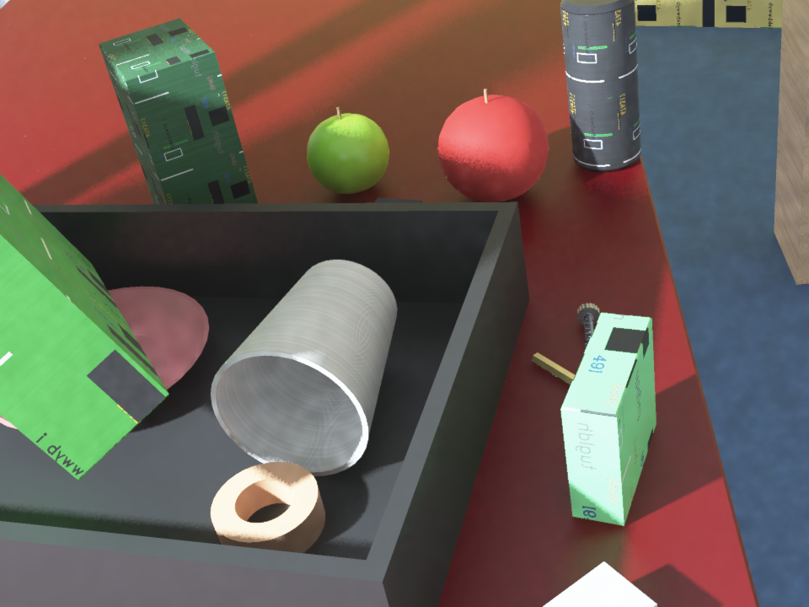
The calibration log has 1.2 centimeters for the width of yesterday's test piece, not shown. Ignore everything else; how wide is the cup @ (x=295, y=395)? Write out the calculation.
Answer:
Distance from the camera ≈ 56.8 cm
Edge pixels: (240, 345), (381, 380)
Size in pixels = √((381 - 240)² + (380 - 345)²) = 145 px
Focal length ≈ 1050 px
True size = distance from the camera · size in pixels / focal length = 56.8 · 145 / 1050 = 7.8 cm
